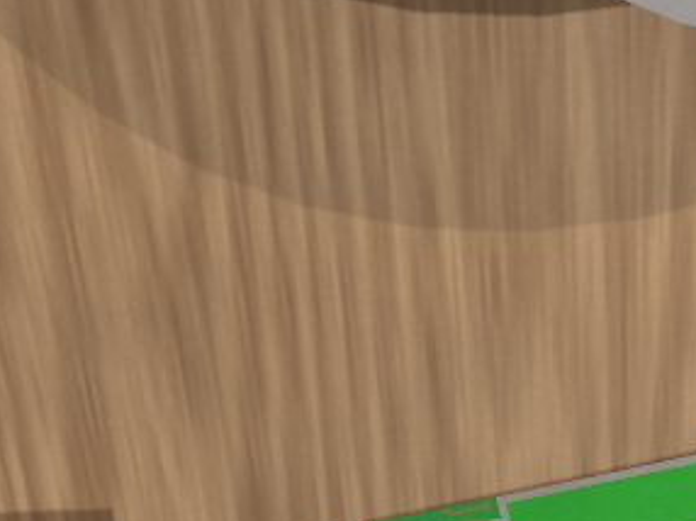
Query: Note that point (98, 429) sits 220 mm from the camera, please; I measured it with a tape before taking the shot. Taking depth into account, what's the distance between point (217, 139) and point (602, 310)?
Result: roughly 64 mm
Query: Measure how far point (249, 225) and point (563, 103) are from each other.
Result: roughly 47 mm
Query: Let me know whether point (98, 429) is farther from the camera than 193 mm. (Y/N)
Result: Y
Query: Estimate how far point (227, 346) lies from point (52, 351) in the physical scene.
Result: roughly 27 mm
